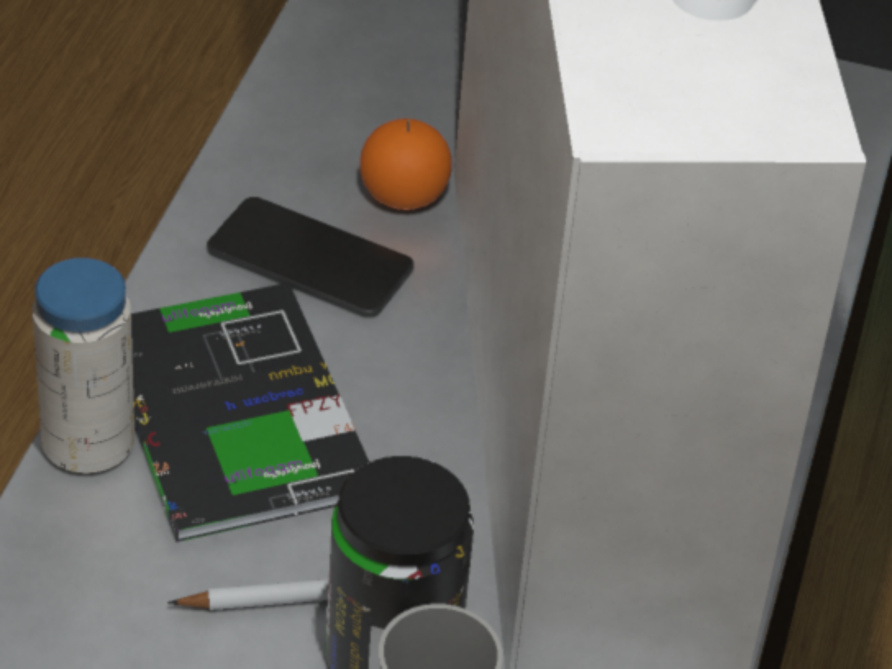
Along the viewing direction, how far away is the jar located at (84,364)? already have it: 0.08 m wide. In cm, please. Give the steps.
Real size = 8.0 cm (from the question)
Opposite edges: (36, 366), (131, 363)
Size in the image = sqrt((131 - 36)^2 + (366 - 363)^2) = 95 px
Focal length: about 2540 px
Depth = focal length * real size / size in the image = 2540 * 8.0 / 95 = 213.9 cm
